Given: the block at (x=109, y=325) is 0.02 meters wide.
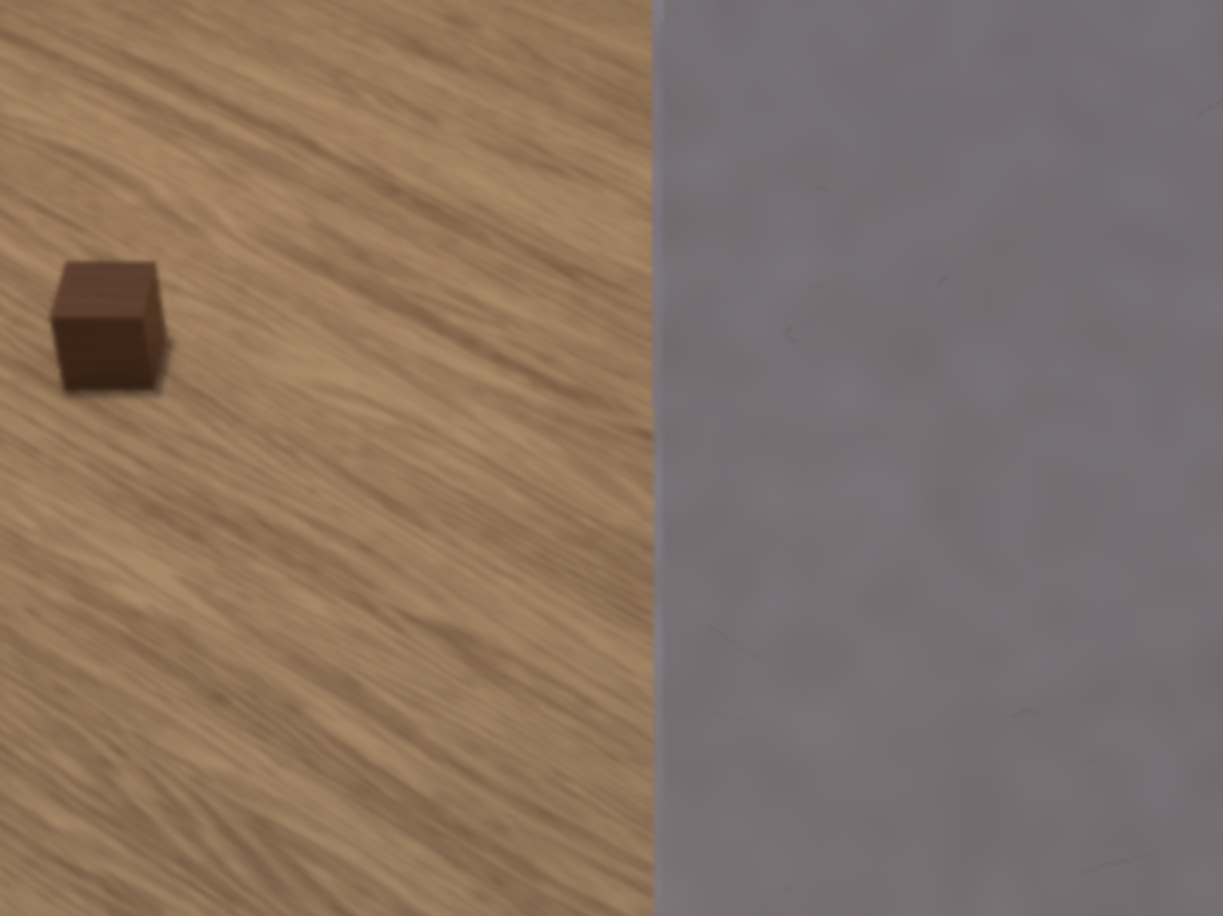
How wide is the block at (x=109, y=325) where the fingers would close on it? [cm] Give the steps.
Real size = 2.0 cm (your figure)
Answer: 2.0 cm
